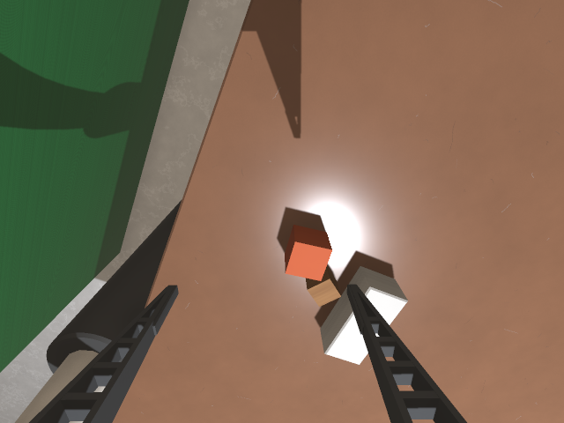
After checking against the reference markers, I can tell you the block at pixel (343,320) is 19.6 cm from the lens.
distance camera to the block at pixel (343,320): 19.6 cm
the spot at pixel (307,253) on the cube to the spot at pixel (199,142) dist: 68.5 cm
